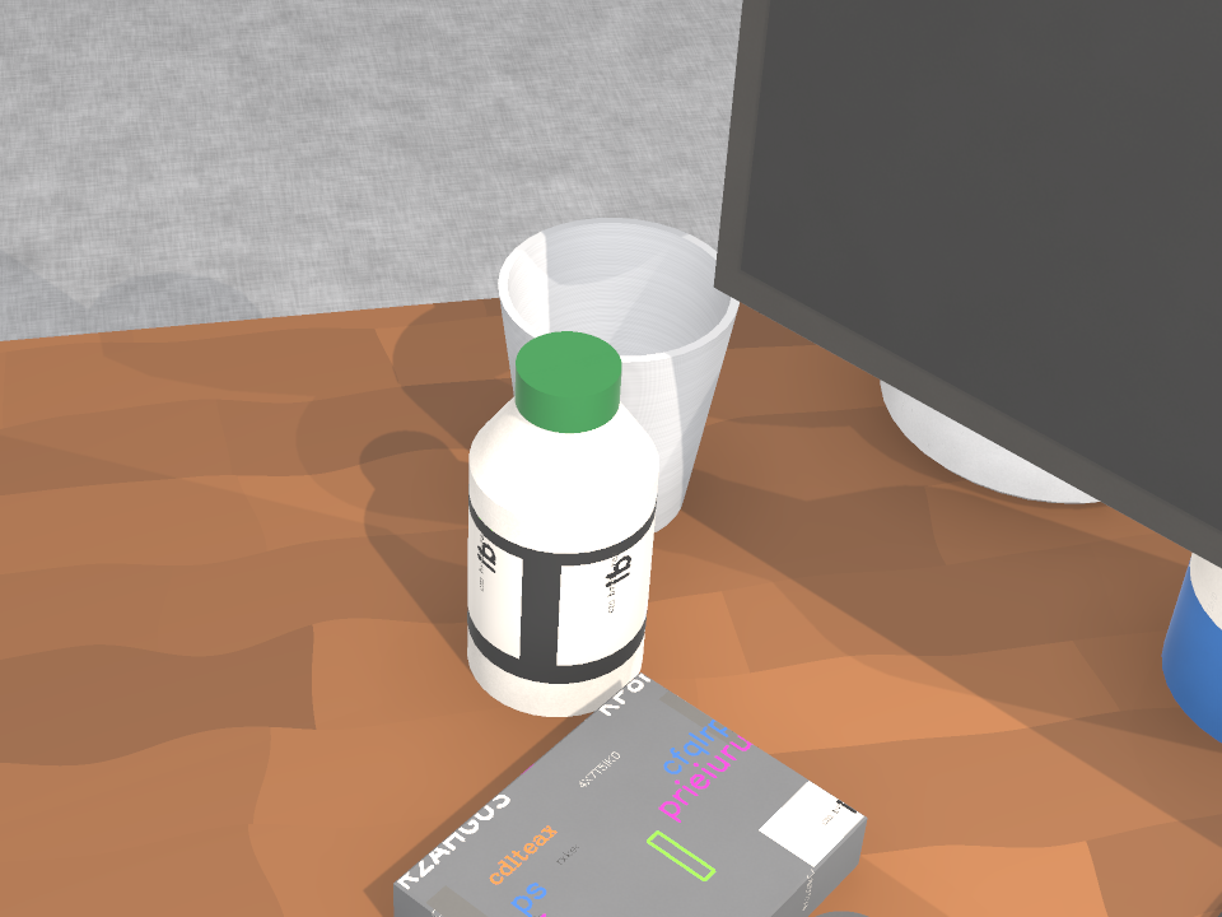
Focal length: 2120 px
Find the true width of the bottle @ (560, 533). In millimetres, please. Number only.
54
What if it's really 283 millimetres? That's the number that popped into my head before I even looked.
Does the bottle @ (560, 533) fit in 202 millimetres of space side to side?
Yes
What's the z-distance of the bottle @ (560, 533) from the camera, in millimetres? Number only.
602
